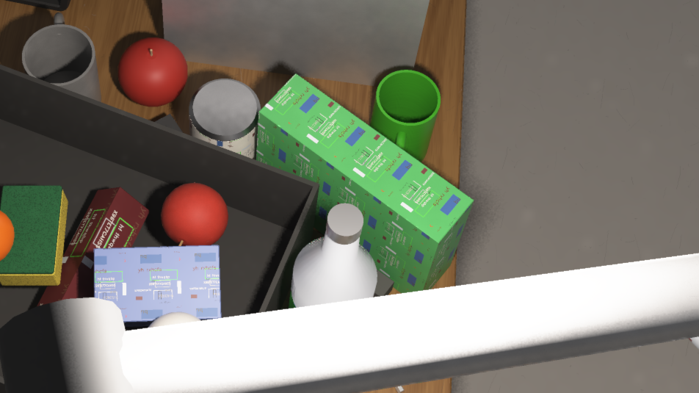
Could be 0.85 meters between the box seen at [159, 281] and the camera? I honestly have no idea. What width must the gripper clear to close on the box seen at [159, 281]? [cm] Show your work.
Distance from the camera ≈ 130.3 cm
Edge pixels: (156, 247), (158, 317)
Span in pixels = √((158 - 156)² + (317 - 247)²) = 70 px
Focal length ≈ 1370 px
True span = distance from the camera × span in pixels / focal length = 130.3 × 70 / 1370 = 6.7 cm
